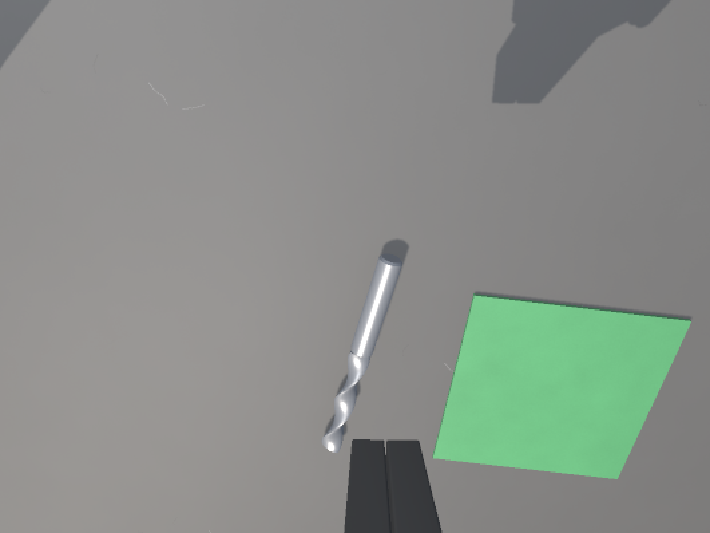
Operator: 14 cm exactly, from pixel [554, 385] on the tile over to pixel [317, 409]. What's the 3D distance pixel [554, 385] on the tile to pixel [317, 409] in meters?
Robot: 0.14 m.
